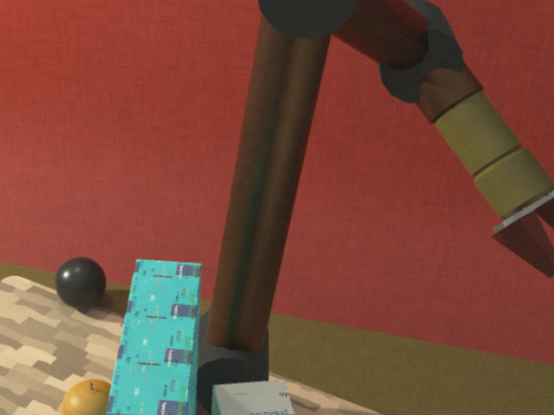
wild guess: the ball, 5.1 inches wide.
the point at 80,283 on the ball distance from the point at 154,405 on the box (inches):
19.1
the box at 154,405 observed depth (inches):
24.7
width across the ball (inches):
2.6
